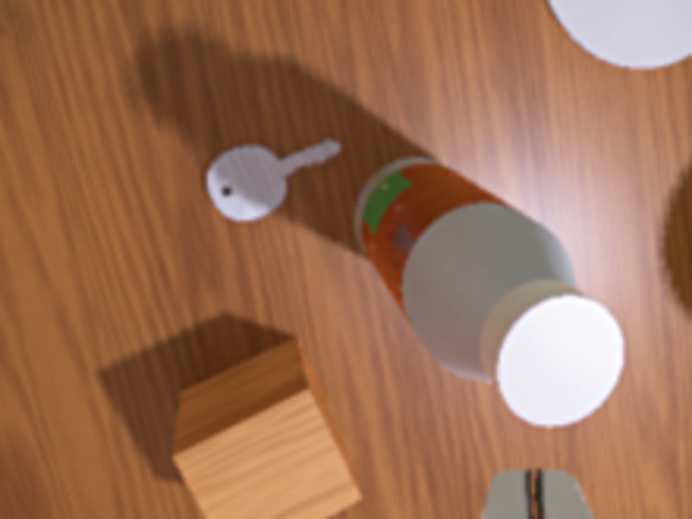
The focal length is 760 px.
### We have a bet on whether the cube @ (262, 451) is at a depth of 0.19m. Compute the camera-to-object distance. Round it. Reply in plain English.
The distance between the lens and the cube @ (262, 451) is 0.27m.

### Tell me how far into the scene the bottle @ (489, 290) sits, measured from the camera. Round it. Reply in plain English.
The depth of the bottle @ (489, 290) is 0.18m.

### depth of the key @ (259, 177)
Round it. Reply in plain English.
The camera is separated from the key @ (259, 177) by 0.29m.

